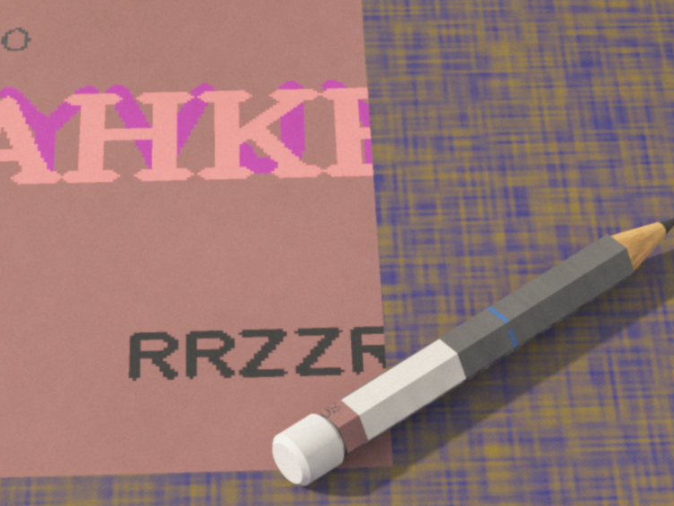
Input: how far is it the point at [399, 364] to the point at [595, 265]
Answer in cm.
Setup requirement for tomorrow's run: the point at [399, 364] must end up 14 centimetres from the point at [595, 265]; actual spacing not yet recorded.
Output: 4.4 centimetres.
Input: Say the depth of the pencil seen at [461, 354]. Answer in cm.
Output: 48.7 centimetres.
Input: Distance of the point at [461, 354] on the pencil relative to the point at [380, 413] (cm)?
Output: 1.9 centimetres.
